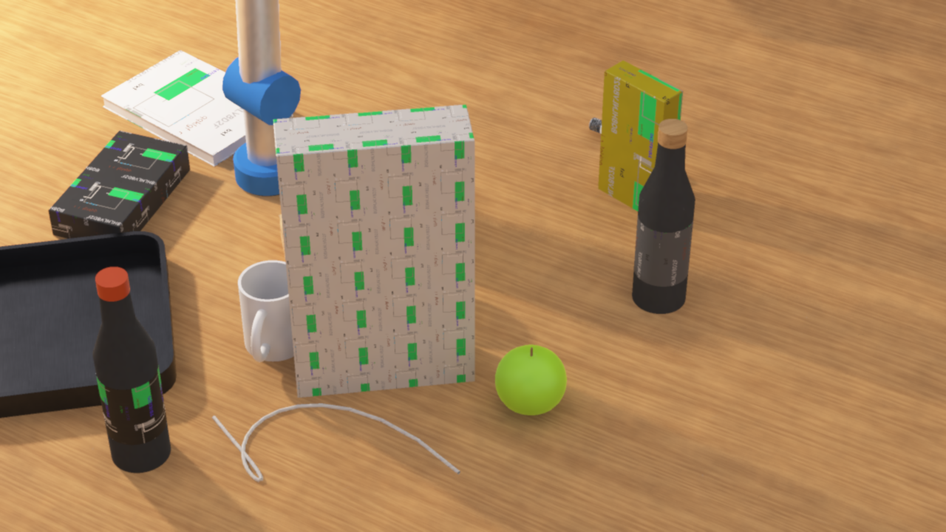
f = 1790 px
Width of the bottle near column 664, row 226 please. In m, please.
0.06 m

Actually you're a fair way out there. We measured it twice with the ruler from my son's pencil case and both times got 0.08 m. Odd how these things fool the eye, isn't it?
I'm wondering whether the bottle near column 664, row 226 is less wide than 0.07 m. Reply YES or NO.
NO

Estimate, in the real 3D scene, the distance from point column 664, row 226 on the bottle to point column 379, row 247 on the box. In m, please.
0.44 m

